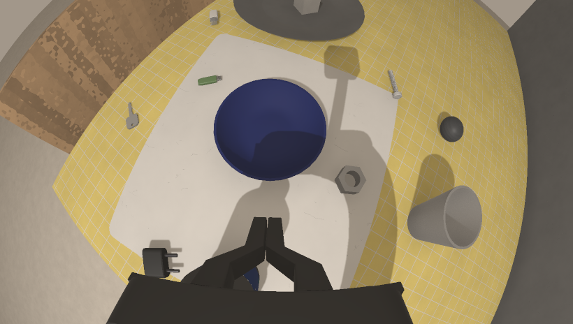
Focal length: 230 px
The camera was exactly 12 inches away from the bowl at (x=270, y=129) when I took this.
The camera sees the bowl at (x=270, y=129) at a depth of 12 inches.
